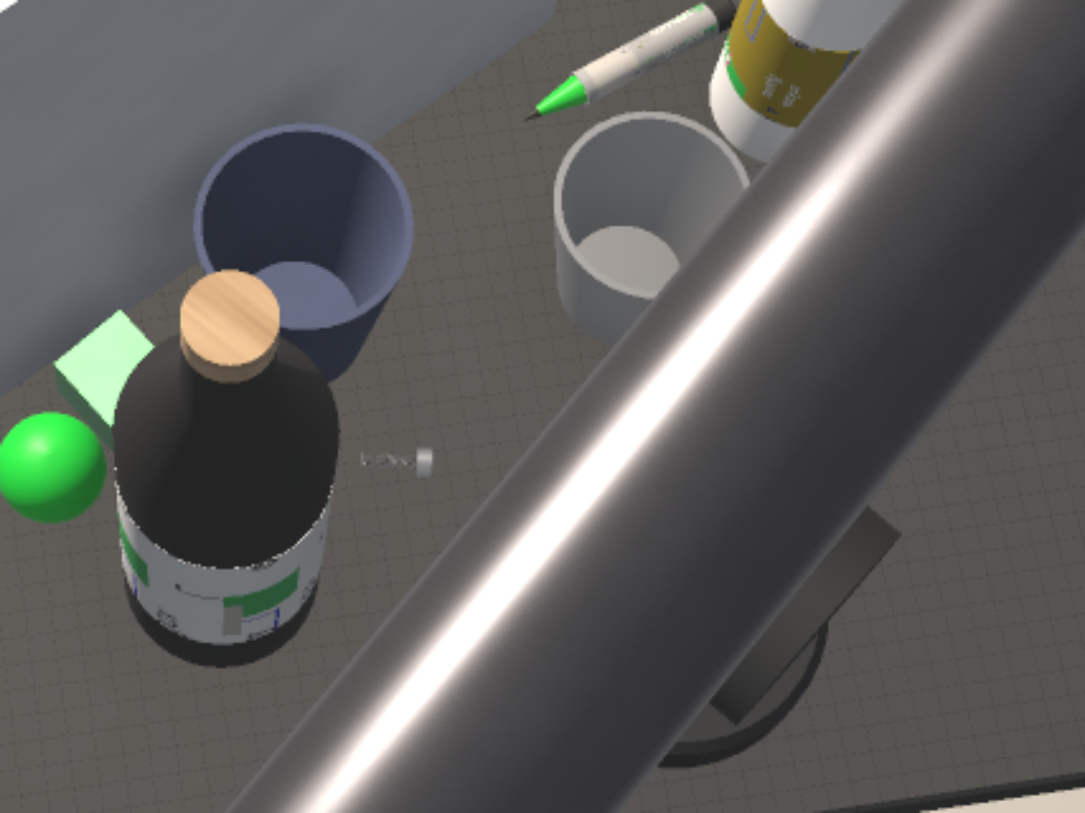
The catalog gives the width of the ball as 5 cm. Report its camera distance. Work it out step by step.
True span = 5.0 cm (from the question)
Edge pixels: (4, 444), (100, 492)
Span in pixels = √((100 - 4)² + (492 - 444)²) = 107 px
Focal length ≈ 3110 px
Depth = focal length × true span / span in pixels = 3110 × 5.0 / 107 = 145.3 cm
